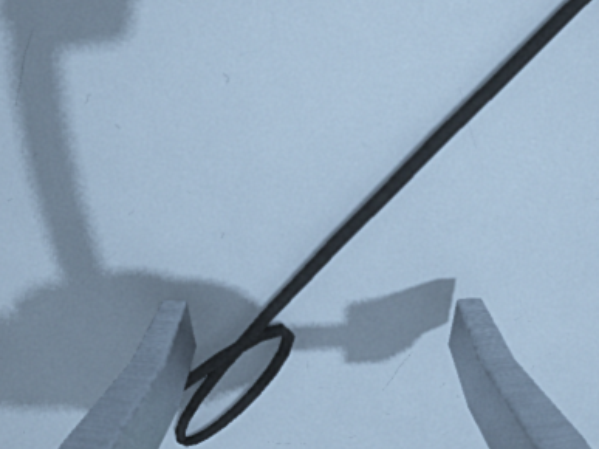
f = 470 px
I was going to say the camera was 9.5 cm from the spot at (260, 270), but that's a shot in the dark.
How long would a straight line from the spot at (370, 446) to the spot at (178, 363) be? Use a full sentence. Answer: The vector from the spot at (370, 446) to the spot at (178, 363) has a length of 11.9 cm.
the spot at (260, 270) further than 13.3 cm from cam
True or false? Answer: true
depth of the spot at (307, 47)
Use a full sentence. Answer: Seen from the camera, the spot at (307, 47) lies at a depth of 12.3 cm.
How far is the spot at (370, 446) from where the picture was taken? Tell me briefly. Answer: The depth of the spot at (370, 446) is 21.1 cm.
